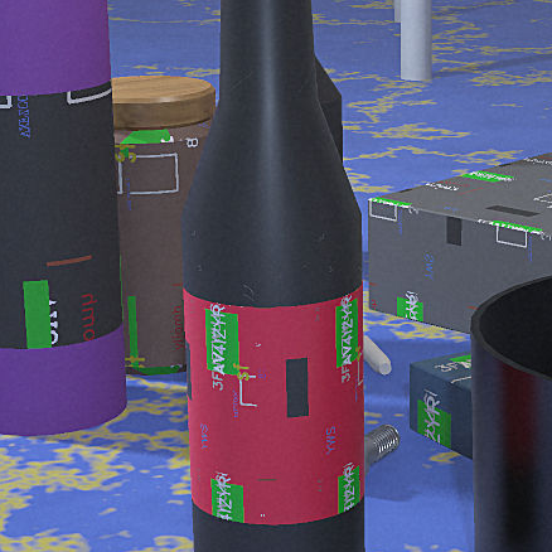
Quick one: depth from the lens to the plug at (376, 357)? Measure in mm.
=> About 902mm.
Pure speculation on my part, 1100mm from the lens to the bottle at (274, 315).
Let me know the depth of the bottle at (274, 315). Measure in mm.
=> About 607mm.
